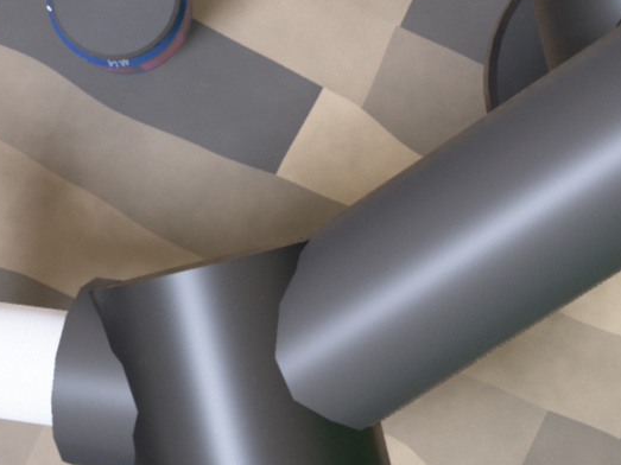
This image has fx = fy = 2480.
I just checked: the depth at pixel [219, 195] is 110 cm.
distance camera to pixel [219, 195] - 110 cm
